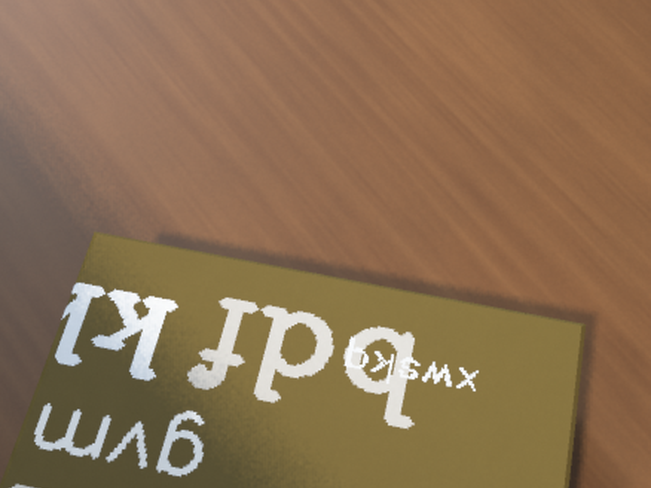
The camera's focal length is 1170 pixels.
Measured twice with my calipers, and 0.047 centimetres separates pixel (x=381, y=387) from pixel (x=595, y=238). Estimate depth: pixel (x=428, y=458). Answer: Somewhere near 17.6 centimetres.
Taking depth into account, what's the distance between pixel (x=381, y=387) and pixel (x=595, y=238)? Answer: I think there's been a mix-up: it looks like 6.6 centimetres, not 0.047 centimetres.
